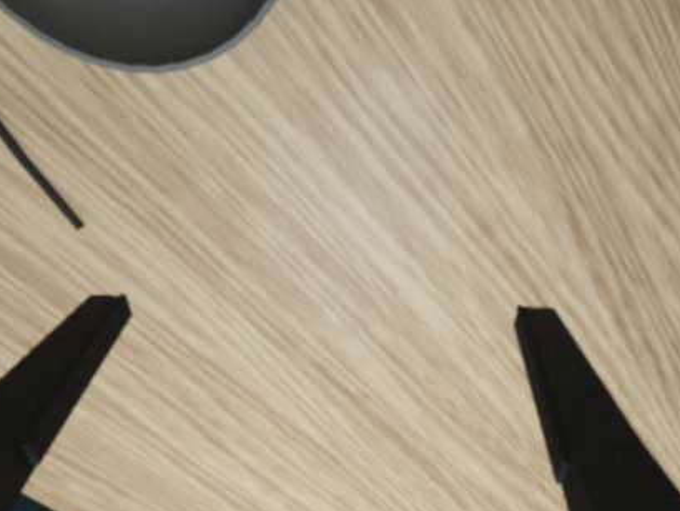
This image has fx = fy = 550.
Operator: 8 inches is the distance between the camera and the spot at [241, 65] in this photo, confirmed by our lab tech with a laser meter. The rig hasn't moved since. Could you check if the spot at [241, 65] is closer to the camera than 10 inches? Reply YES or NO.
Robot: YES
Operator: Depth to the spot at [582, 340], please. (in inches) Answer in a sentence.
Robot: It's 10 inches away.
